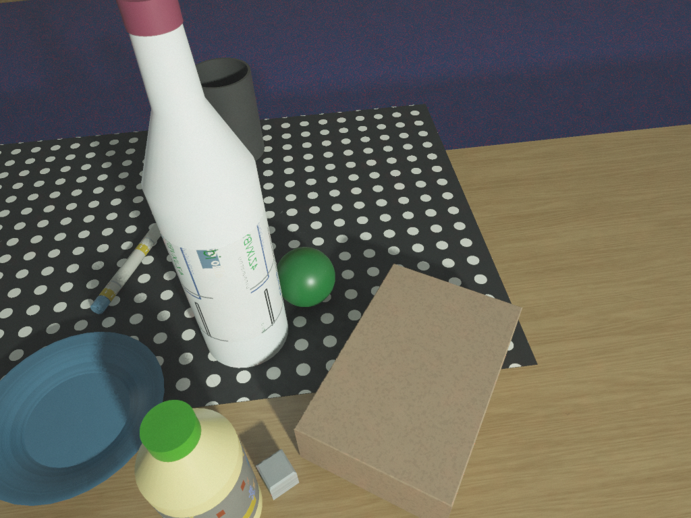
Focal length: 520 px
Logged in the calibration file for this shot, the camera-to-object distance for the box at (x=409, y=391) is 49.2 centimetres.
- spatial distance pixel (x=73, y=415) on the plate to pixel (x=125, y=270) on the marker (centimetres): 19.9
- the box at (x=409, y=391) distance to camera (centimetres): 49.2
